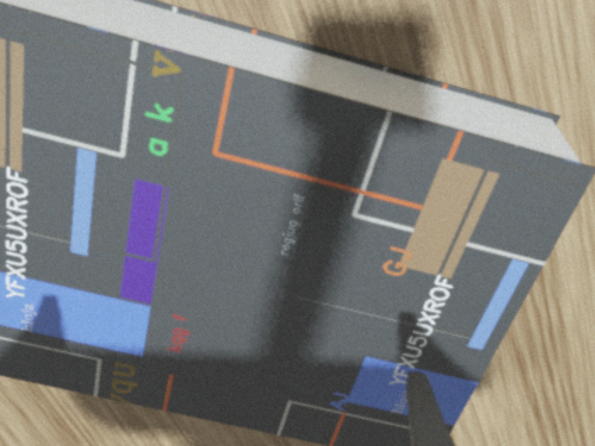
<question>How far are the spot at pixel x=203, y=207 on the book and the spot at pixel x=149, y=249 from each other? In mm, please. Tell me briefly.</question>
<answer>Around 21 millimetres, point to point.</answer>
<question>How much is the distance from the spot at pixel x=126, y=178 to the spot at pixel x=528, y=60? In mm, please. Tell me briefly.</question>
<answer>roughly 110 millimetres</answer>
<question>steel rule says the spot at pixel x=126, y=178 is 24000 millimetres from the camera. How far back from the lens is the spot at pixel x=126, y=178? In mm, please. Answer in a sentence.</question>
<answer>Roughly 155 millimetres. The 24000 millimetres figure must have the wrong number or unit.</answer>
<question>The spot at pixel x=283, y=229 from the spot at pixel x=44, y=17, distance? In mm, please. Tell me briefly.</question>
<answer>Straight line: 73 millimetres.</answer>
